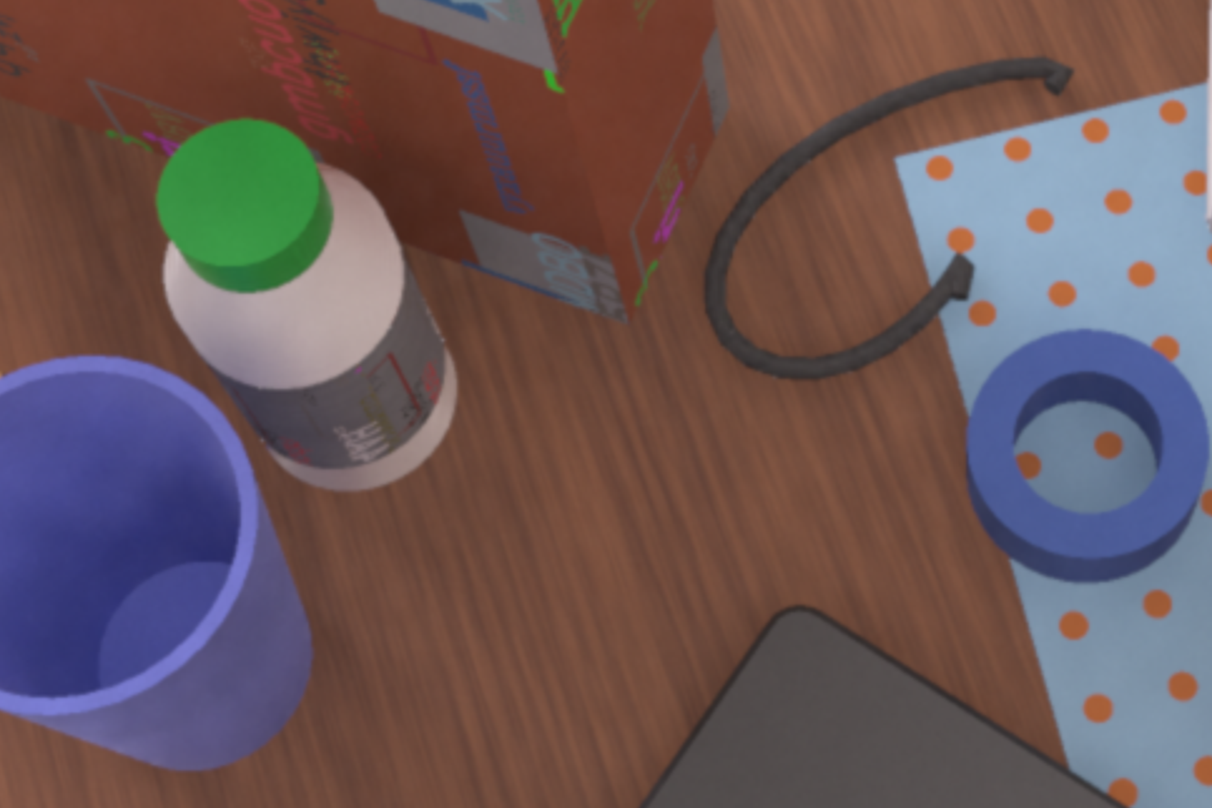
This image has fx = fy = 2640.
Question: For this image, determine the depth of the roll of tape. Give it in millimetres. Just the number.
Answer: 571

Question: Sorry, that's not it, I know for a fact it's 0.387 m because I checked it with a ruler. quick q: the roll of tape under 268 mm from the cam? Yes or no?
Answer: no

